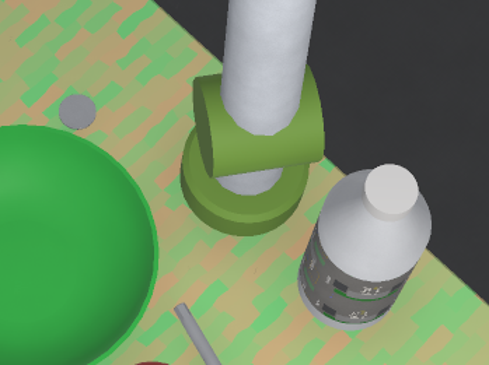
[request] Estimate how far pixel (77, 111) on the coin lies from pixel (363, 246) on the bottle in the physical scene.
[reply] Around 10 inches.
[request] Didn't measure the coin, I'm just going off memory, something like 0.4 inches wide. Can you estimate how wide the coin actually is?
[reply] 0.9 inches, roughly.
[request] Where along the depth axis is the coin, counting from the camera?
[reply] 49.4 inches.
